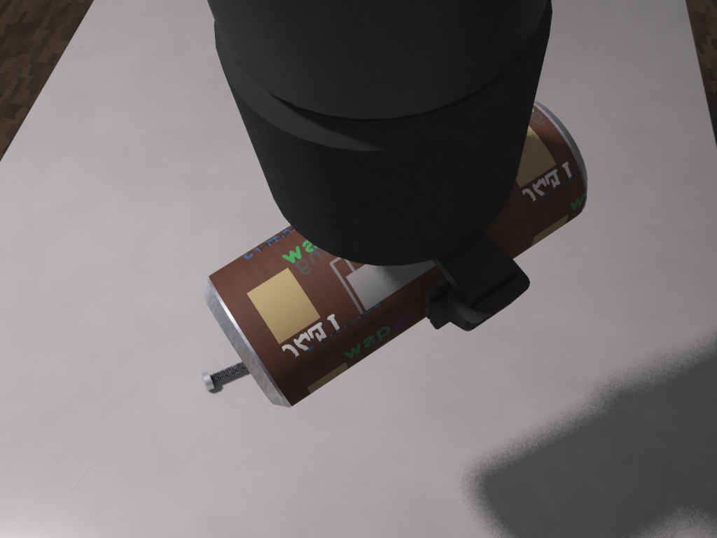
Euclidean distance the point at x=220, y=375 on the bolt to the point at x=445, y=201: 297 mm.
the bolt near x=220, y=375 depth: 426 mm.
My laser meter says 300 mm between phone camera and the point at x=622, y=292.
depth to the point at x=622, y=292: 300 mm.
